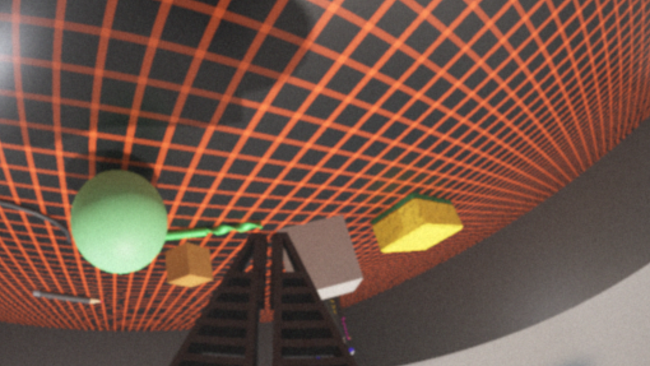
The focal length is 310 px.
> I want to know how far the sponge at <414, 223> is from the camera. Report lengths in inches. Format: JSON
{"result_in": 11.1}
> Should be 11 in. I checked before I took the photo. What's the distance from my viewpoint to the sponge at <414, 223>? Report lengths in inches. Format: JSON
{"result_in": 11}
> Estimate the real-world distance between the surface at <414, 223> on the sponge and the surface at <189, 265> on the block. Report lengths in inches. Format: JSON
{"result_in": 8}
